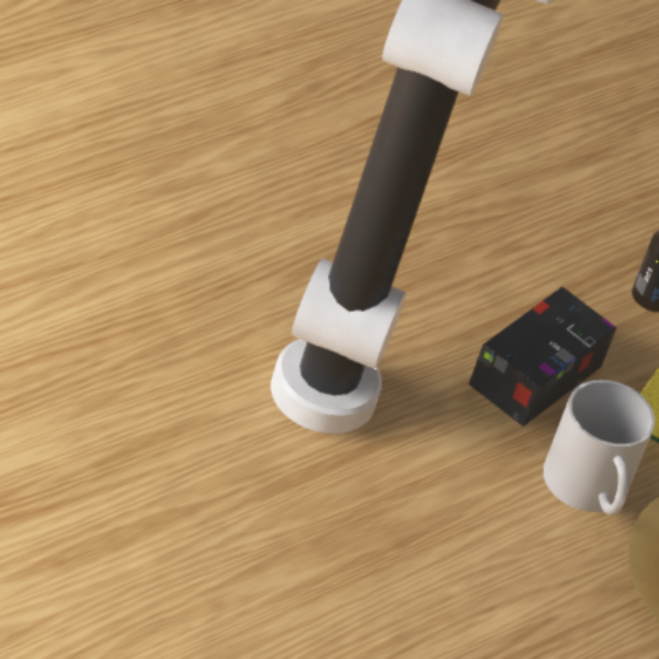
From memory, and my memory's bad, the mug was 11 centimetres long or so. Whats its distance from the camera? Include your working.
Actual size ≈ 13.1 cm
Opposite edges: (574, 507), (622, 385)
Size in the image = √((622 − 574)² + (507 − 385)²) = 131 px
Focal length ≈ 3900 px
Distance from the camera = focal length × actual size ÷ size in the image = 3900 × 13.1 ÷ 131 = 390.0 cm
